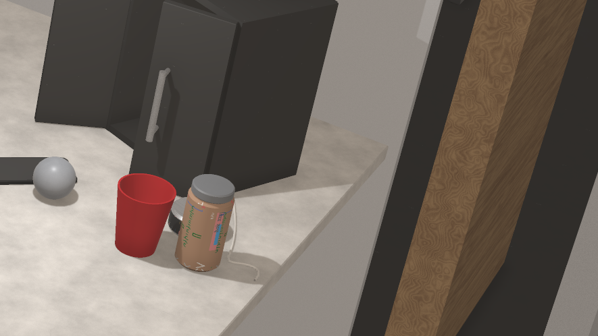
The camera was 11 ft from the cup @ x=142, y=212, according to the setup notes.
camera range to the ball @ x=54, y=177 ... 11.4 ft.
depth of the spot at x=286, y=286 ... 14.1 ft.
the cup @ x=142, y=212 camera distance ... 11 ft.
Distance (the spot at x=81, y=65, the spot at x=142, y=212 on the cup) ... 1.6 ft.
